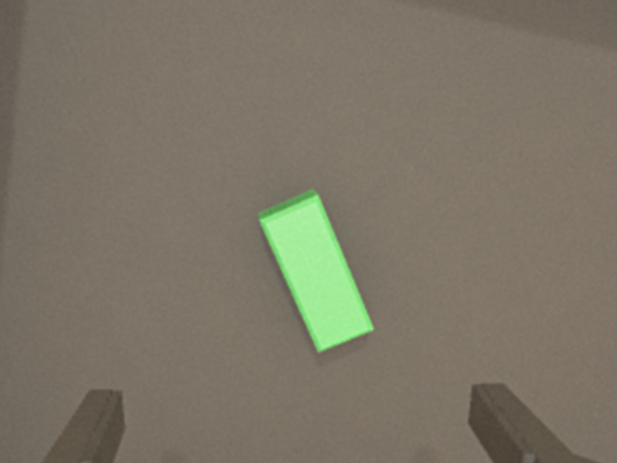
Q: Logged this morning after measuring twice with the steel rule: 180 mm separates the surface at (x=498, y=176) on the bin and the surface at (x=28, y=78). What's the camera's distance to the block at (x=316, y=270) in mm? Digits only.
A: 211
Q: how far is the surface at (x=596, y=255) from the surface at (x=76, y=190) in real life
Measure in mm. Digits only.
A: 208
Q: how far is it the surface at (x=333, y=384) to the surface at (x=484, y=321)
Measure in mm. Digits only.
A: 68
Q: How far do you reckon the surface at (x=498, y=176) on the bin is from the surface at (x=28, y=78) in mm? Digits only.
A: 180
